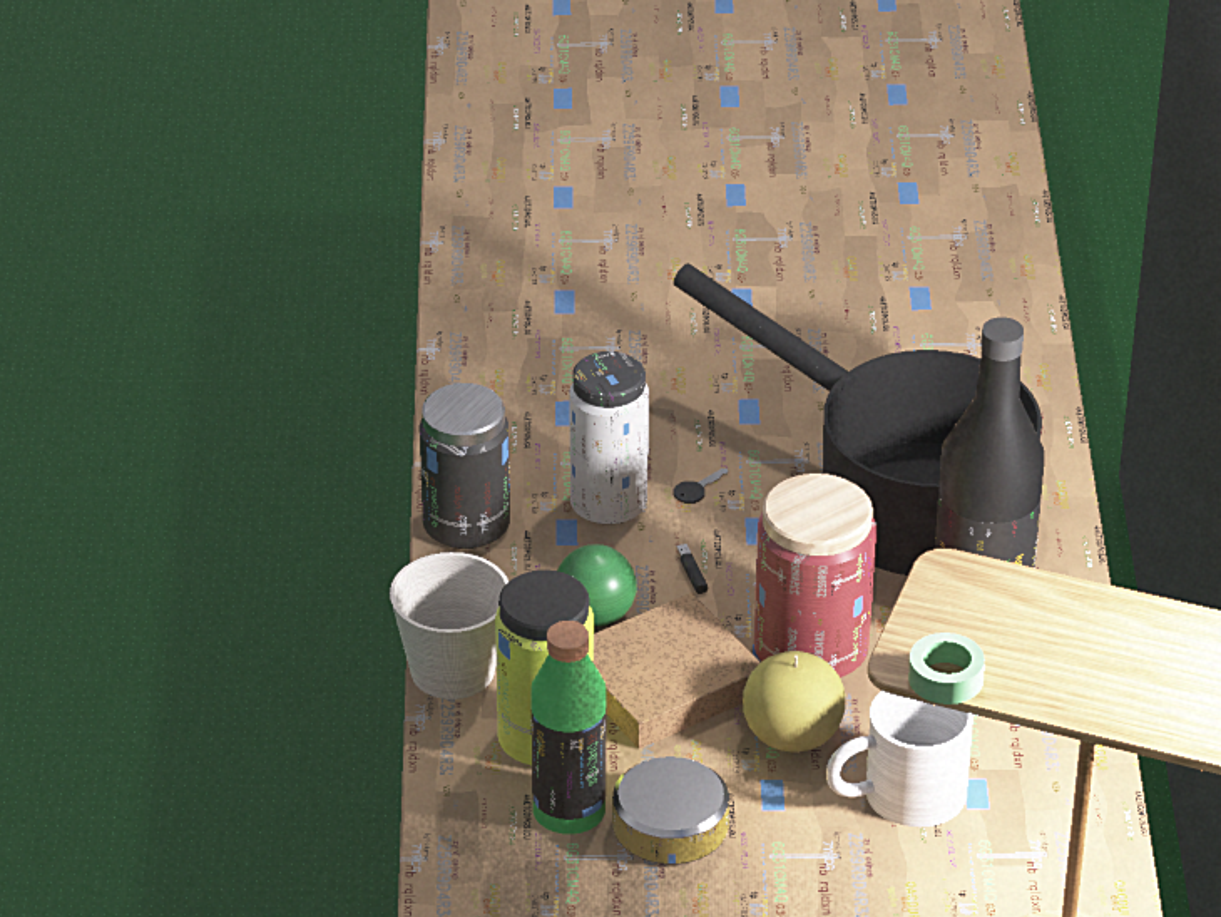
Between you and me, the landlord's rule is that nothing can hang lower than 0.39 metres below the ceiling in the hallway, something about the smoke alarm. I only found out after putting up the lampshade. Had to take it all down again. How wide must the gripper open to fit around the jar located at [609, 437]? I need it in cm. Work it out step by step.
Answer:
Distance: about 330.0 cm
Opposite edges: (571, 438), (646, 438)
Span in pixels = 646 - 571 = 75 px
Focal length: about 4220 px
Actual span = distance * span in pixels / focal length = 330.0 * 75 / 4220 = 5.9 cm
